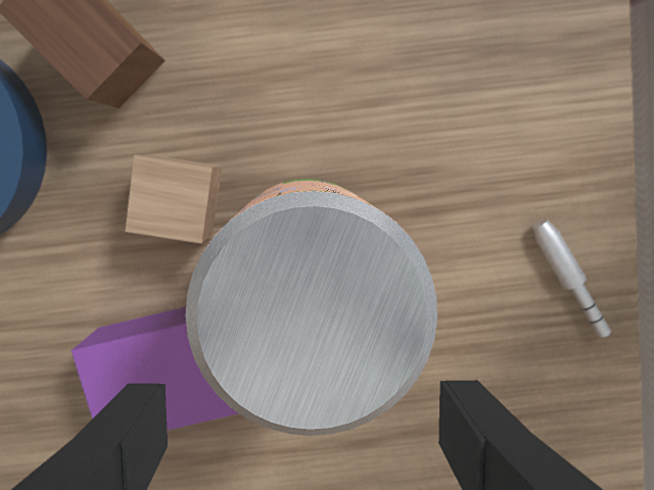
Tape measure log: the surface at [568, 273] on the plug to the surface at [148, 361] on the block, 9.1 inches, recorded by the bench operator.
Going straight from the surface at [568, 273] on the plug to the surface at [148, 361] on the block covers 9.1 inches.
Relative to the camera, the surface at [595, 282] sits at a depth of 13.6 inches.
